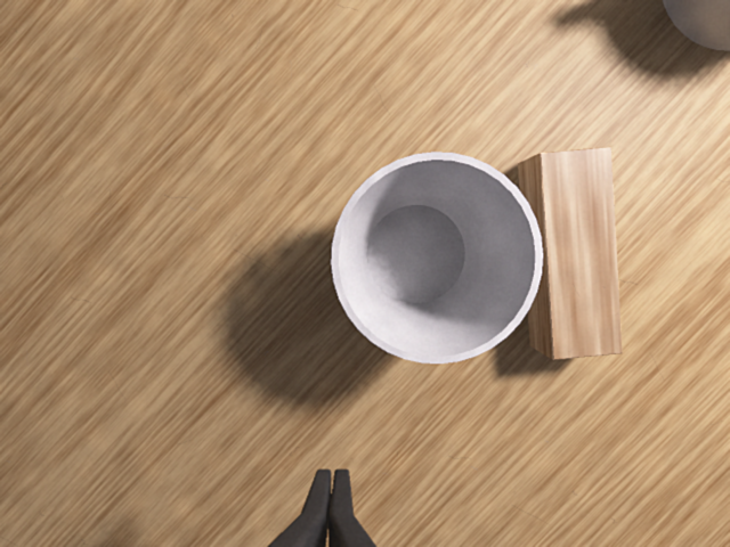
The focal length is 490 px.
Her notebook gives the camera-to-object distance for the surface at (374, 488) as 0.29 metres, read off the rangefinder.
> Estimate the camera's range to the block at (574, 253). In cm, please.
24.8
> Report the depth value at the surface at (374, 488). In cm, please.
29
